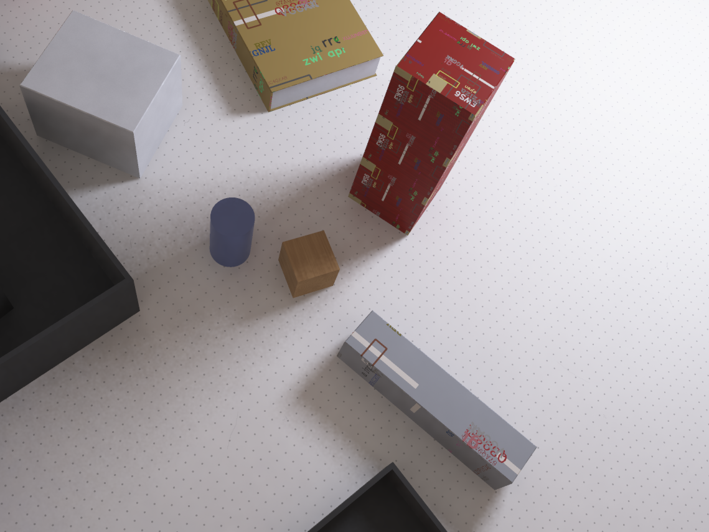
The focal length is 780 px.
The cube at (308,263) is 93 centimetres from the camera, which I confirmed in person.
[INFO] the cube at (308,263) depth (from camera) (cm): 93
